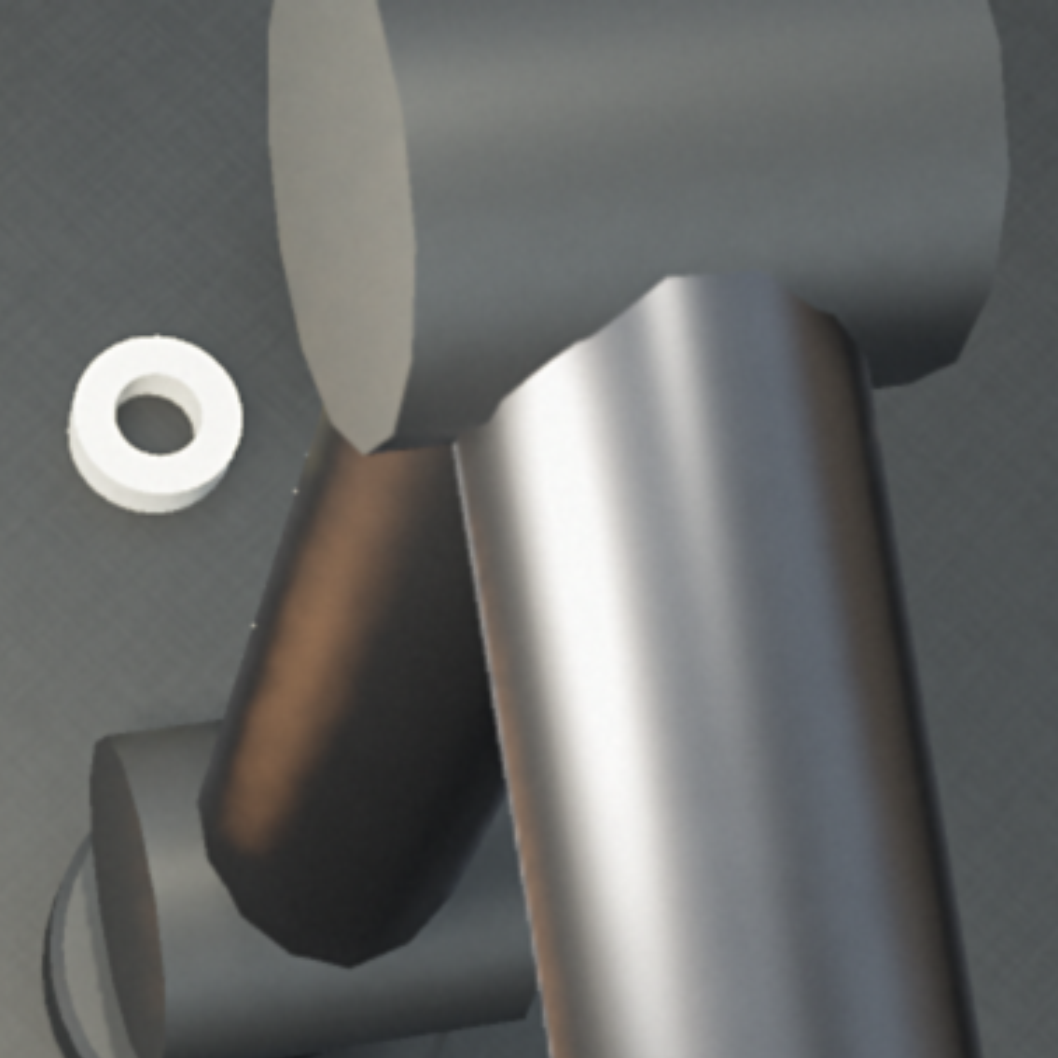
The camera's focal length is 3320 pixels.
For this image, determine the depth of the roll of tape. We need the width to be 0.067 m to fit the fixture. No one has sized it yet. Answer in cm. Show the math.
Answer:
Physical size ≈ 5.7 cm
Edge pixels: (75, 398), (229, 450)
Size in the image = sqrt((229 - 75)^2 + (450 - 398)^2) = 163 px
Depth = focal length * physical size / size in the image = 3320 * 5.7 / 163 = 116.1 cm
